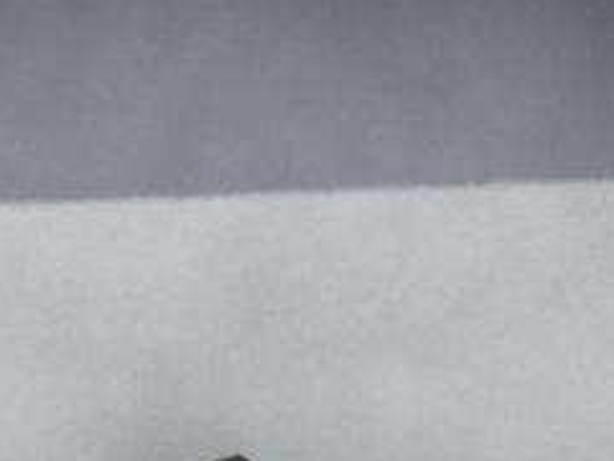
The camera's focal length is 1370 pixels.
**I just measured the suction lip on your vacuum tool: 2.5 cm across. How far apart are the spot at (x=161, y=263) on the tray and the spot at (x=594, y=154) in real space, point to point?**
About 5.7 cm

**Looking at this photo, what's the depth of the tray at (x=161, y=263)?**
About 17.4 cm

